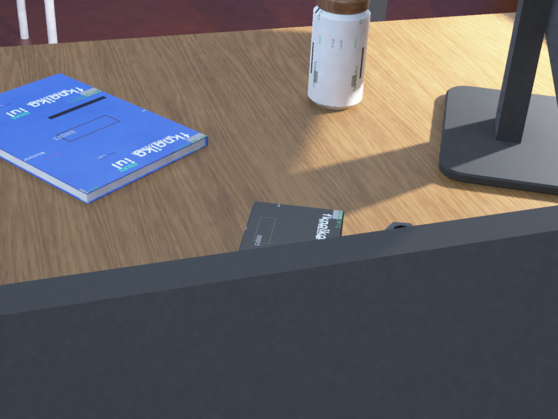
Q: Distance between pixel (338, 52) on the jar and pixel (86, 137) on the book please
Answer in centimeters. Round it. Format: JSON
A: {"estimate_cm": 28}
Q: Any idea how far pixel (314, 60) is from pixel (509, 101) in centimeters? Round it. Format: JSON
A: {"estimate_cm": 21}
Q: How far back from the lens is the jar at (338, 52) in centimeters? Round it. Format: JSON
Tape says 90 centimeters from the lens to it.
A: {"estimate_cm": 90}
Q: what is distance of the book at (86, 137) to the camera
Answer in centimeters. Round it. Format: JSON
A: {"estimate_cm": 83}
